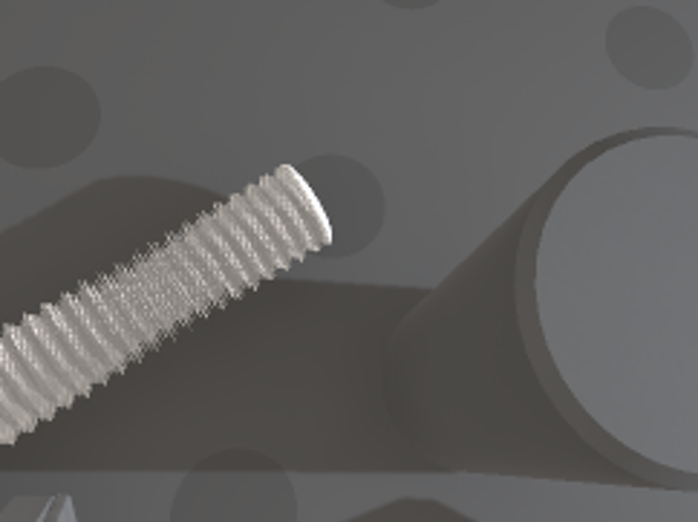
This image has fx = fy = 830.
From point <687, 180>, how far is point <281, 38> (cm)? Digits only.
10.6
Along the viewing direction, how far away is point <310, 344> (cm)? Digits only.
14.8
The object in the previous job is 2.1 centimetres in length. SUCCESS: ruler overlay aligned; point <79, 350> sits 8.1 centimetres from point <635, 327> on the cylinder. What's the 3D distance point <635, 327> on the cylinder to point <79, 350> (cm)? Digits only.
8.1
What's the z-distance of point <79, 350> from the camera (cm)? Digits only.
11.9
